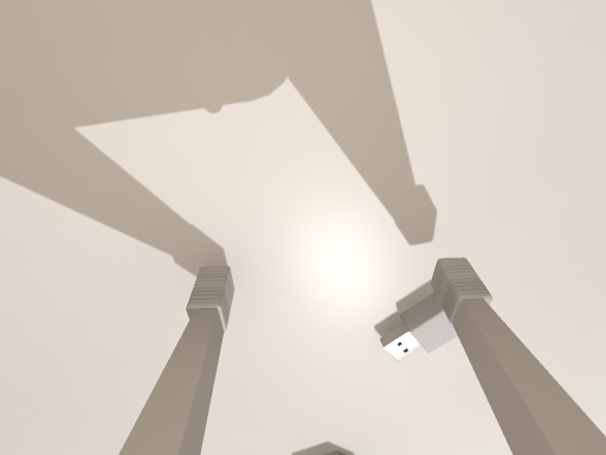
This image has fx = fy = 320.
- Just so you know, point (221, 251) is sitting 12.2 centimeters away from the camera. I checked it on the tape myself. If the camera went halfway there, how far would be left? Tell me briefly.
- It works out to 6.1 centimeters.
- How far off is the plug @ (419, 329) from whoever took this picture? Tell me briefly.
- 14.1 centimeters.
